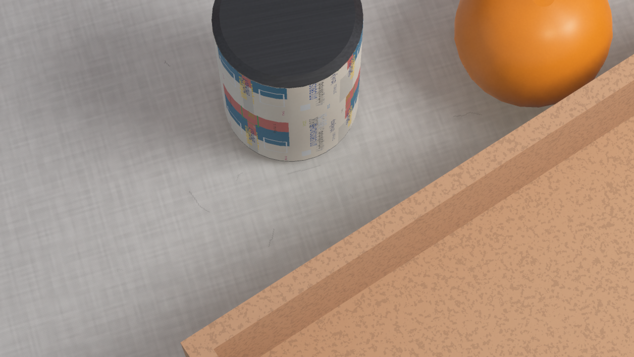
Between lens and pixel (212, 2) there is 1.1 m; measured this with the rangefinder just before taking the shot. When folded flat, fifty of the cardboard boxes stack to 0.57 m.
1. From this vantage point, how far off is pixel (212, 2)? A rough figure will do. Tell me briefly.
Using the given value, 1.1 m.
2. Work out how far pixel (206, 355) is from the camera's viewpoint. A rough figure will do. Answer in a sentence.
The depth is 0.91 m.
